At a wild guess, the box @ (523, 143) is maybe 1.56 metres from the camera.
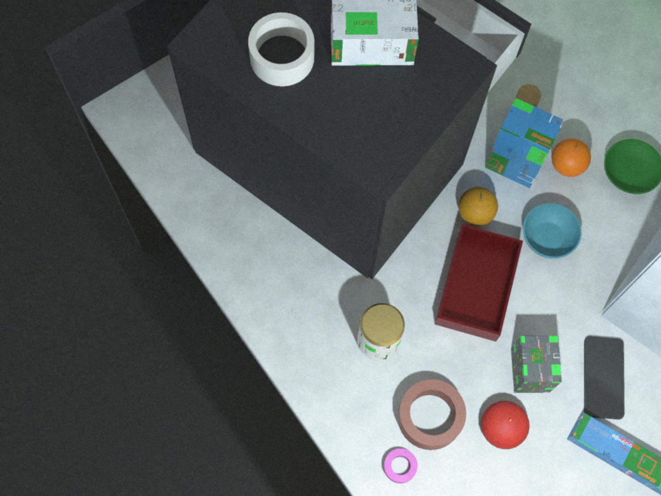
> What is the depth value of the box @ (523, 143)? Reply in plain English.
I'd estimate 1.77 metres.
